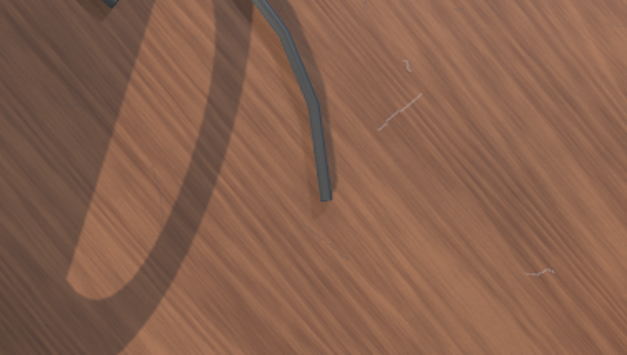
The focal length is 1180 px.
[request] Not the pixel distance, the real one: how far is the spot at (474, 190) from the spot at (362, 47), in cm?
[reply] 6.2
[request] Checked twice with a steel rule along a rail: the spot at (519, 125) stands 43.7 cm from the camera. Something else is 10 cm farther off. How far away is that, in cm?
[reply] 53.7
